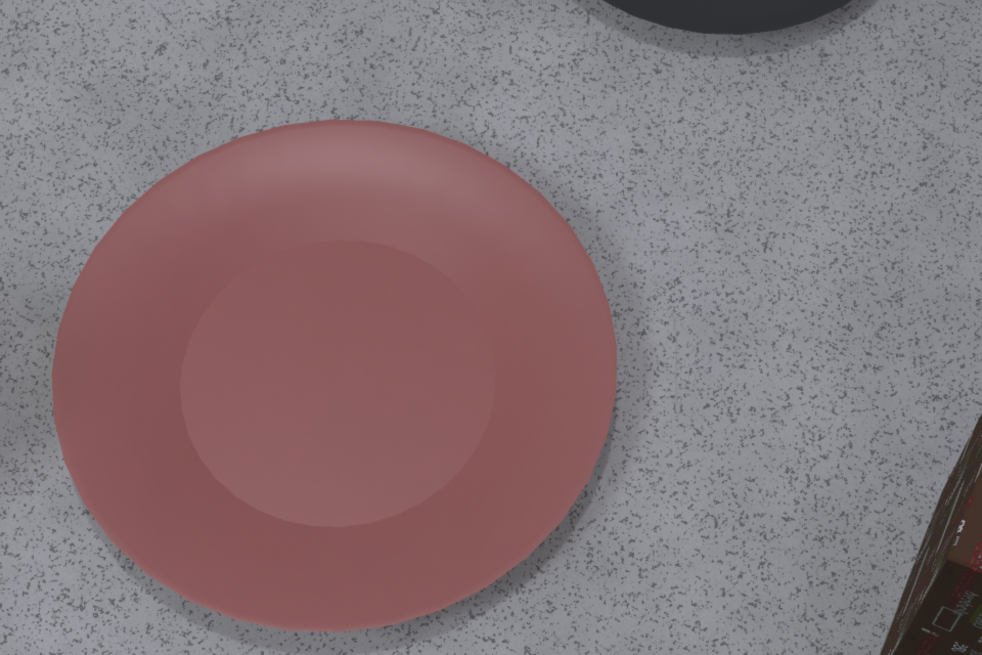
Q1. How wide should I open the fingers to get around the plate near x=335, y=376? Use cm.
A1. 19.4

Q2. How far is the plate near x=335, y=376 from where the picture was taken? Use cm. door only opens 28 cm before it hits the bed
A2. 72.7

